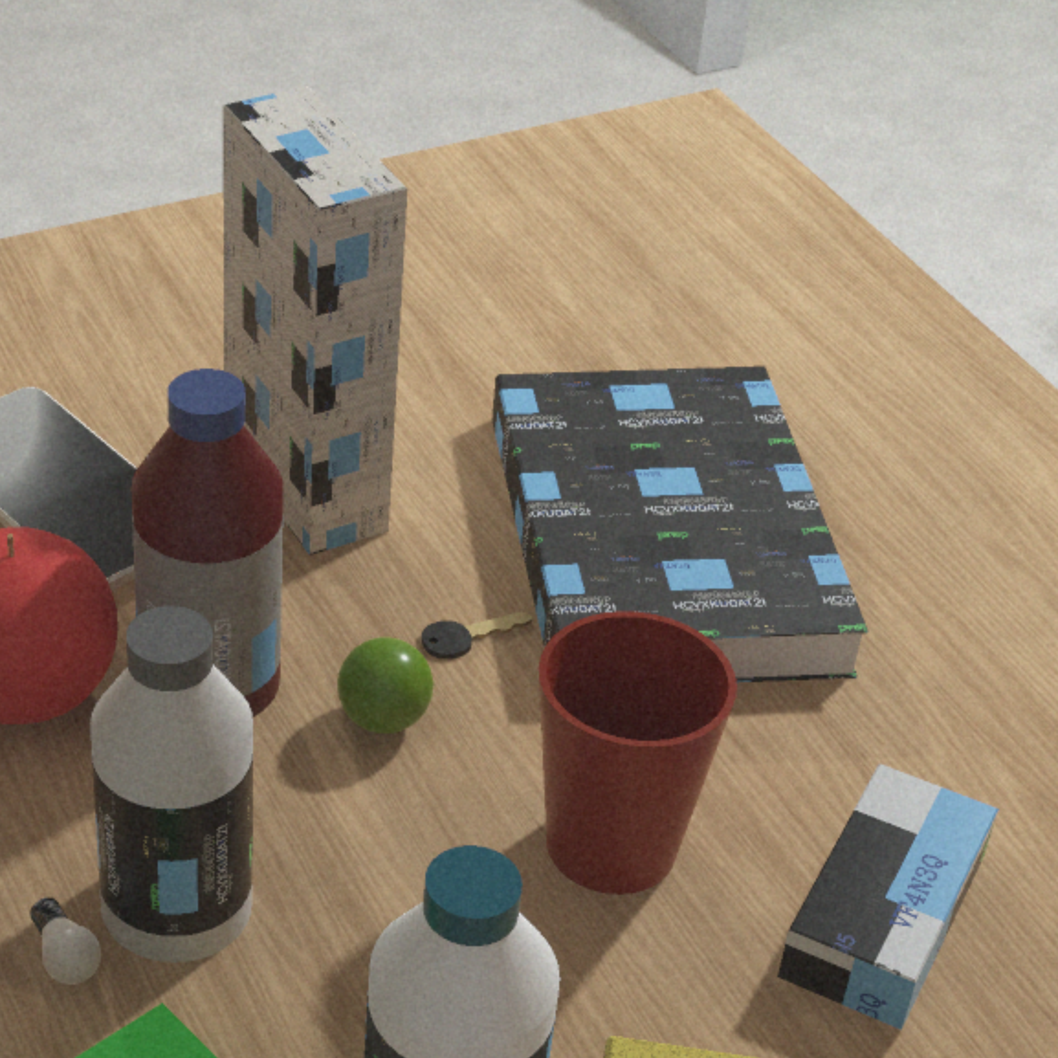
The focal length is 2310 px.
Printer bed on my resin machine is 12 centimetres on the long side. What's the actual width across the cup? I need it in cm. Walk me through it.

Distance ≈ 85.1 cm
Opposite edges: (543, 752), (714, 752)
Size in the image = 714 − 543 = 171 px
Actual size = distance × size in the image / focal length = 85.1 × 171 / 2310 = 6.3 cm
